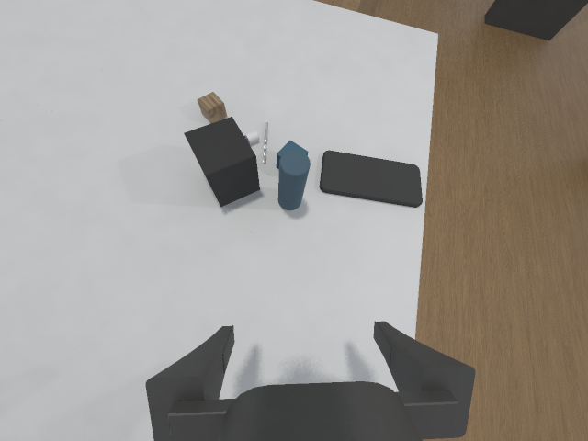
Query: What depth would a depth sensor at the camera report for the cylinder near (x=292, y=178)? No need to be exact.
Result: about 23 cm
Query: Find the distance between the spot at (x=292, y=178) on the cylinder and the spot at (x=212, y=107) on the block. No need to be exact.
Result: about 19 cm
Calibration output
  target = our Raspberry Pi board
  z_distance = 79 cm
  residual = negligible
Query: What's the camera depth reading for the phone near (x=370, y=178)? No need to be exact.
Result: about 33 cm
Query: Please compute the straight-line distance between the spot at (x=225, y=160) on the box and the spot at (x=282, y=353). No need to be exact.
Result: about 21 cm
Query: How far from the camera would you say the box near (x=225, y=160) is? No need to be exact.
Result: about 24 cm
